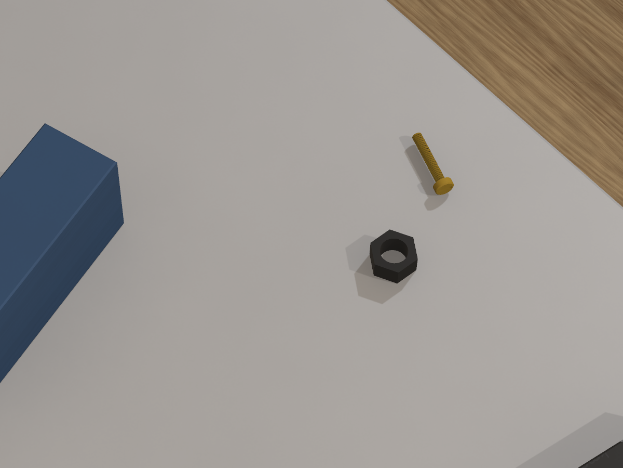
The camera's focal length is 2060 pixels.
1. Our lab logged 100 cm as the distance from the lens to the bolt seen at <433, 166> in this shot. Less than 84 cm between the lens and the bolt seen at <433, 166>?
No.
